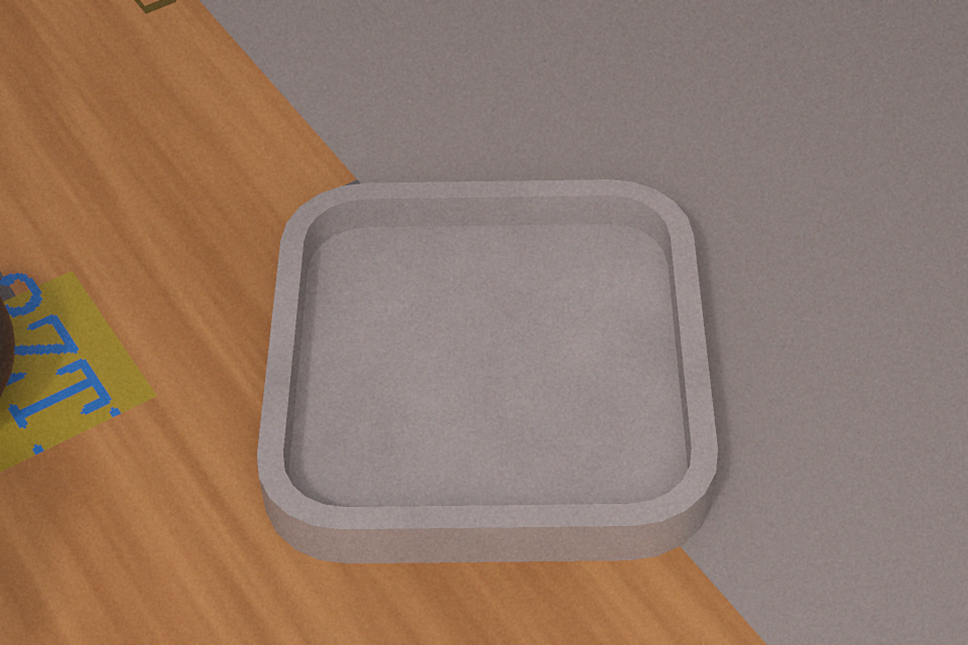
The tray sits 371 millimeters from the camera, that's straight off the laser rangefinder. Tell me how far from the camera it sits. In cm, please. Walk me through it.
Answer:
Distance ≈ 37.1 cm (from the question)
There's nothing to calculate: the depth is 37.1 cm.
